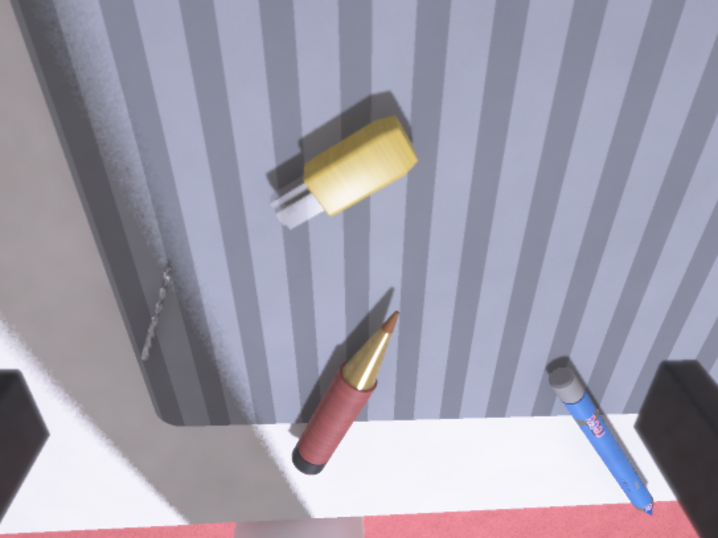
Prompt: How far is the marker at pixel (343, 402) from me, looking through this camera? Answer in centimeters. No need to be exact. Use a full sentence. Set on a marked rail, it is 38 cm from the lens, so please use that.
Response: The marker at pixel (343, 402) has a depth from the camera of 38 cm.

